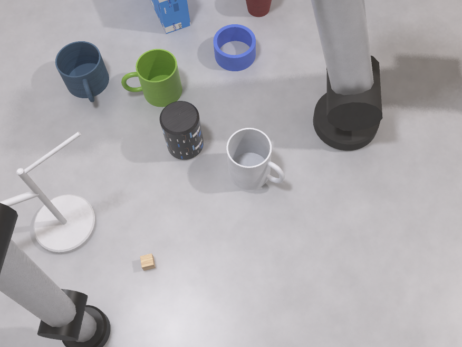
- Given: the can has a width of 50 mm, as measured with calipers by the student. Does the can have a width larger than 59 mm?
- No.
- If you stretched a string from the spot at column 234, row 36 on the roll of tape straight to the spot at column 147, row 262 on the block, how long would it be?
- 388 mm.
